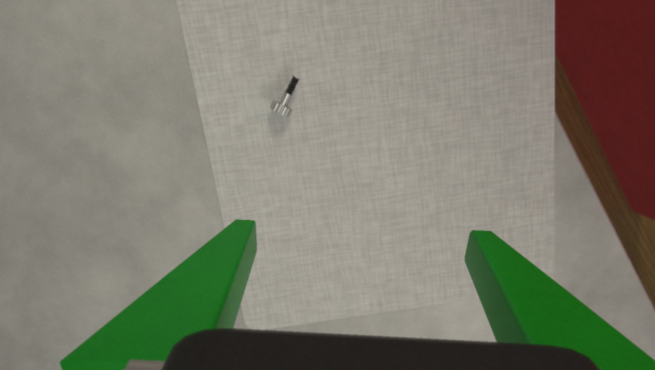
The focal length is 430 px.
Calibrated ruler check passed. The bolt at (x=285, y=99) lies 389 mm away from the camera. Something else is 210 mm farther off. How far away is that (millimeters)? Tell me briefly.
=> That comes to 599 mm.
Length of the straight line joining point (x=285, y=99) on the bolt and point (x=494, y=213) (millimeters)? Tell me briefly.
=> I get 243 mm.
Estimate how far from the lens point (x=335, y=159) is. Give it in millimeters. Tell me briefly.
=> 420 mm from the camera.
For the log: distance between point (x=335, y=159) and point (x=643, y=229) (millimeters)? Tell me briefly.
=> It comes to 1568 mm.
